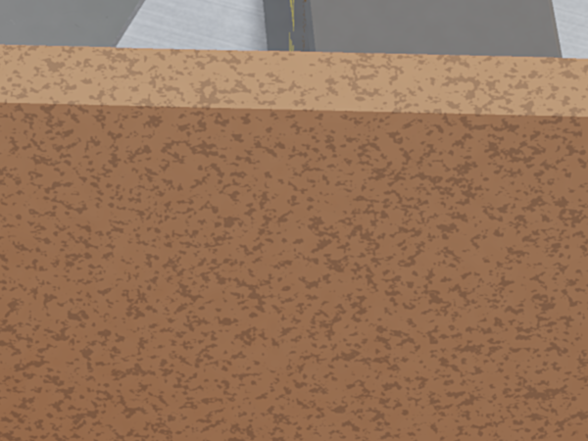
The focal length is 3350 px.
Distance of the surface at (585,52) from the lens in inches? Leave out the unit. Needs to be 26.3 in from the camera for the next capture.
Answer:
25
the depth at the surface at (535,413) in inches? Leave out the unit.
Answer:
16.2
